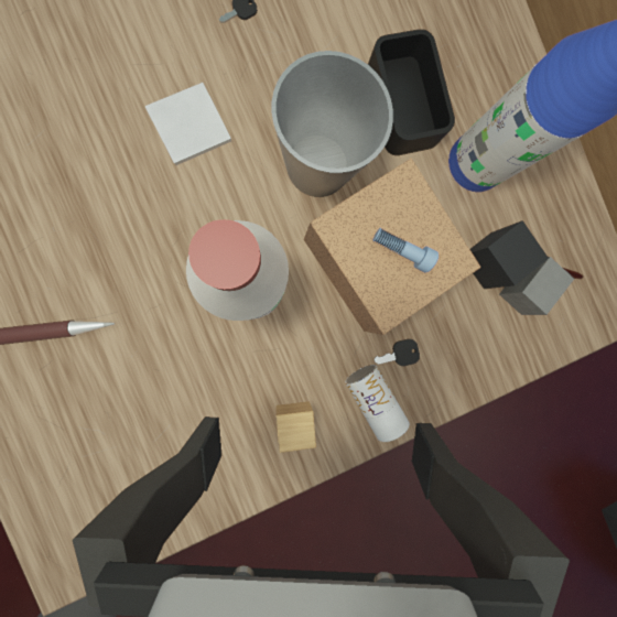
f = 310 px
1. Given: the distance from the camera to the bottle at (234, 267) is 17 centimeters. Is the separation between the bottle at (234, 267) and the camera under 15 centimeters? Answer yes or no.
No.
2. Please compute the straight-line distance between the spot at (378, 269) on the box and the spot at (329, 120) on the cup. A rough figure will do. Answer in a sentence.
A straight line from the spot at (378, 269) on the box to the spot at (329, 120) on the cup would be 18 centimeters long.
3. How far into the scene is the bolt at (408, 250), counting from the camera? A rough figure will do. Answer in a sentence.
In camera coordinates, the bolt at (408, 250) has a depth of 30 centimeters.
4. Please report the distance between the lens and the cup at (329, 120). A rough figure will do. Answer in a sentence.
The range from the camera to the cup at (329, 120) is 36 centimeters.
